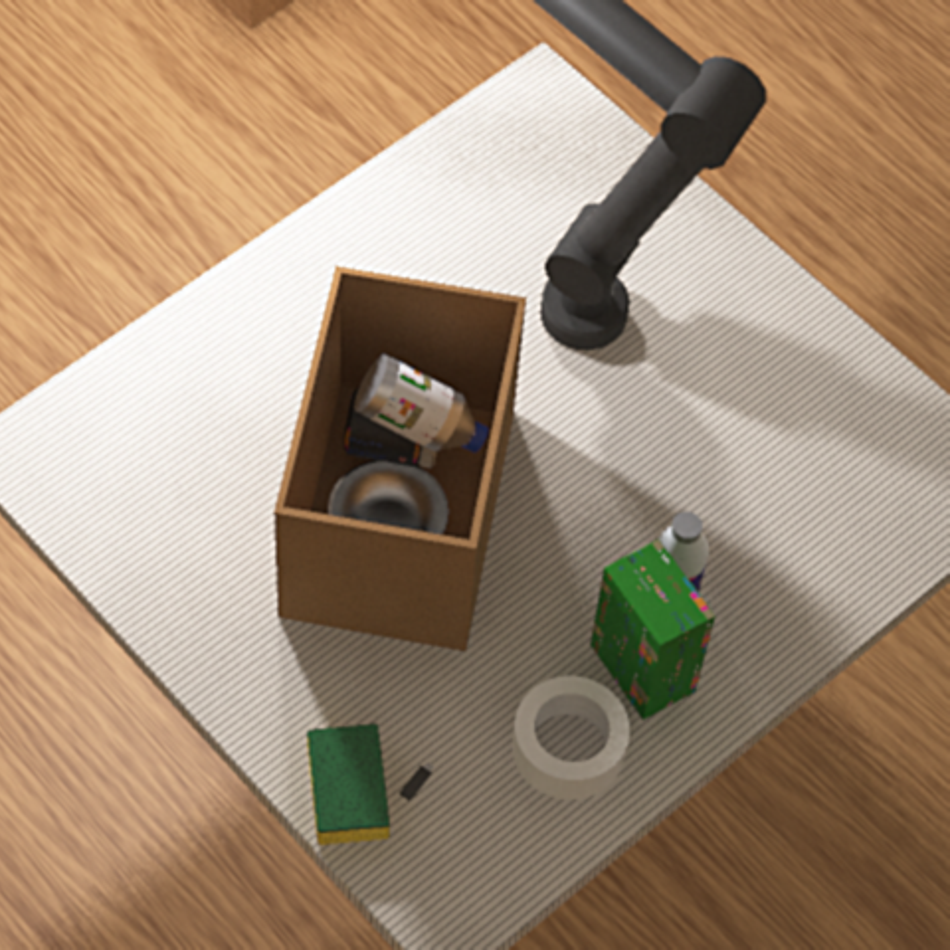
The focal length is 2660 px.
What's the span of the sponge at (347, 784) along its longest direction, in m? 0.12 m.
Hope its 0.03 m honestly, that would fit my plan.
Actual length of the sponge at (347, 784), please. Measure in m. 0.12 m.
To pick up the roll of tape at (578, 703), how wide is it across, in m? 0.11 m.
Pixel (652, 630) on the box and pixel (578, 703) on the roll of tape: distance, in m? 0.15 m.
